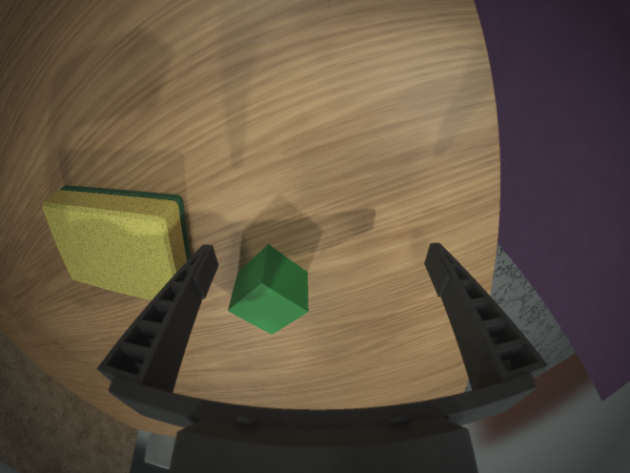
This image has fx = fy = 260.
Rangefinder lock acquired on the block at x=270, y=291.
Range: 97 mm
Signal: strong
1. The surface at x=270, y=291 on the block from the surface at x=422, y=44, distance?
105 mm
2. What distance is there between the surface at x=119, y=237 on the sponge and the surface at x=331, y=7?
Straight line: 114 mm.
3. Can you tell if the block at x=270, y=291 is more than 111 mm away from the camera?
no
